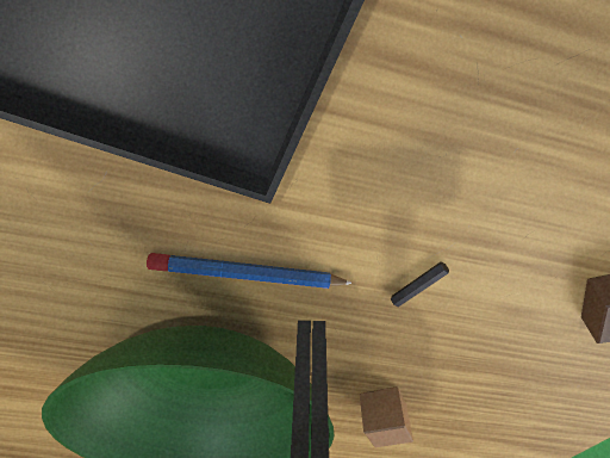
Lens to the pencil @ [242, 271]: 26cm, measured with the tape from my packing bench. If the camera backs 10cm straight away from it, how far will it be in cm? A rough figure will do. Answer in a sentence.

Going by the figure you gave, it's 36cm.

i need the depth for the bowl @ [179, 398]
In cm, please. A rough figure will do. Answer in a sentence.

Measured from the camera, the bowl @ [179, 398] is 37cm away.

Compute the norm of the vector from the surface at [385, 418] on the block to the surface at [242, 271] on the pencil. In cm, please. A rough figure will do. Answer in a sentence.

Taking depth into account, the surface at [385, 418] on the block and the surface at [242, 271] on the pencil are 21cm apart.

